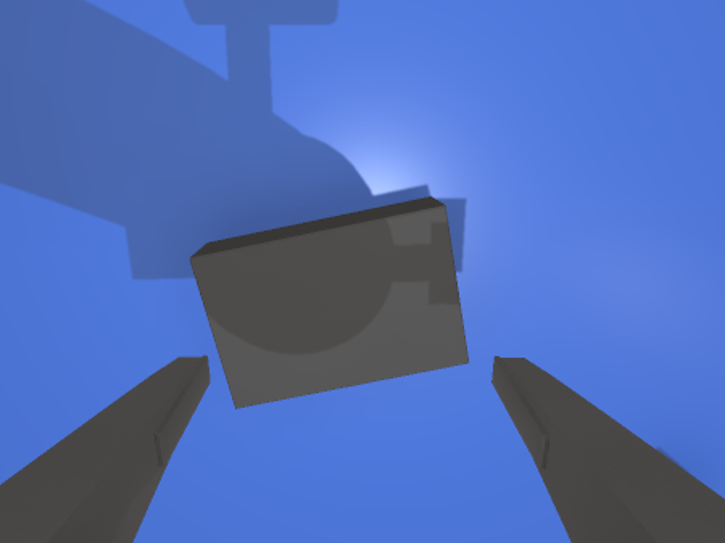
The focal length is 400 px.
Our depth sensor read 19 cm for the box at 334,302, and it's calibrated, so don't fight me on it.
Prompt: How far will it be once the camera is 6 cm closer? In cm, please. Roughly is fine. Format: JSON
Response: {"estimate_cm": 13}

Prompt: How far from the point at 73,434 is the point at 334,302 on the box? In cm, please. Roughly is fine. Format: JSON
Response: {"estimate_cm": 11}

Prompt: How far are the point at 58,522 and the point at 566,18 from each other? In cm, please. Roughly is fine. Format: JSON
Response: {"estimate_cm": 25}

